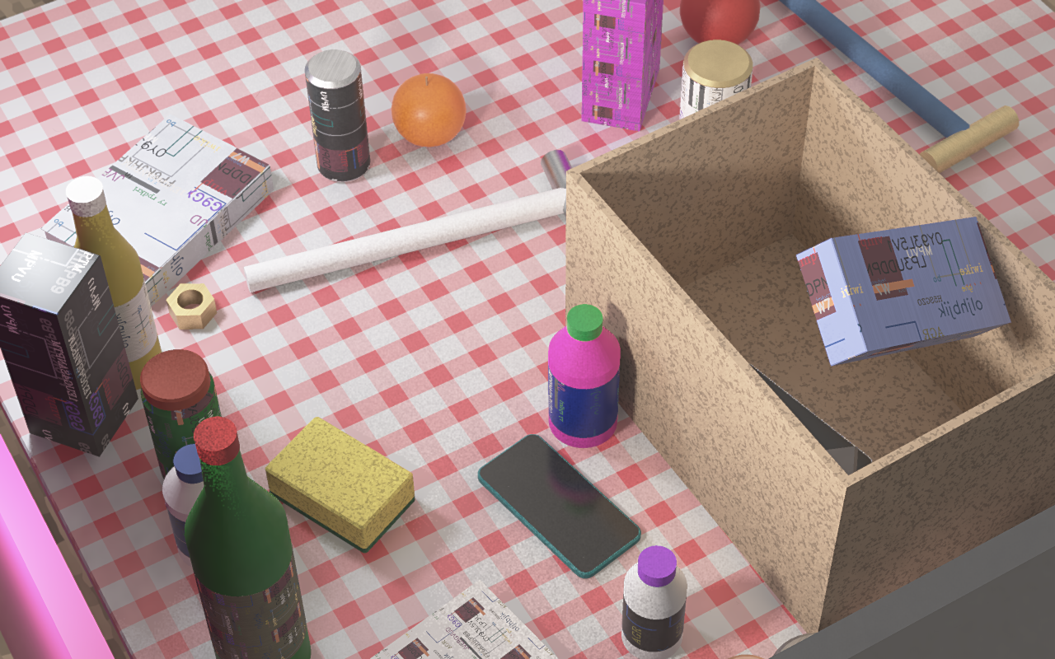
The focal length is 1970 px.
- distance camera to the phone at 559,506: 1.68 m.
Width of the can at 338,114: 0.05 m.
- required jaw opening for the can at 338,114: 0.05 m.
